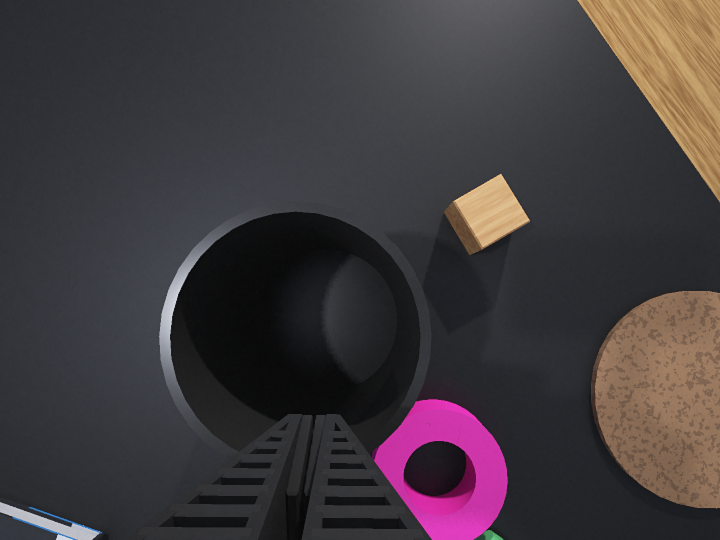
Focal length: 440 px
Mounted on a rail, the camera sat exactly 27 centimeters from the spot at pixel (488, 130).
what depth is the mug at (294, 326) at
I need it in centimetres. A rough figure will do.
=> About 26 centimeters.
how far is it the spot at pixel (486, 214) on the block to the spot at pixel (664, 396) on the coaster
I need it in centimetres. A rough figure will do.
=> About 15 centimeters.
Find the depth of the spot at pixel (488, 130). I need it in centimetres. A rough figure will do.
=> 27 centimeters.
